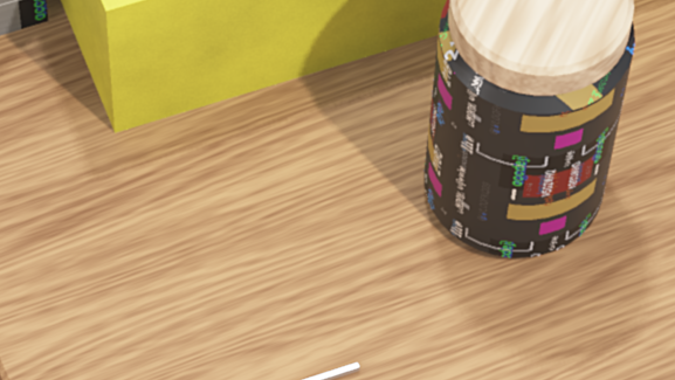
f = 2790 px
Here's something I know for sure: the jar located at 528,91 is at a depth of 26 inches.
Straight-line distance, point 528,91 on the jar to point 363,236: 3.4 inches.
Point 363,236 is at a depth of 28.7 inches.
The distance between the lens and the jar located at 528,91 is 26 inches.
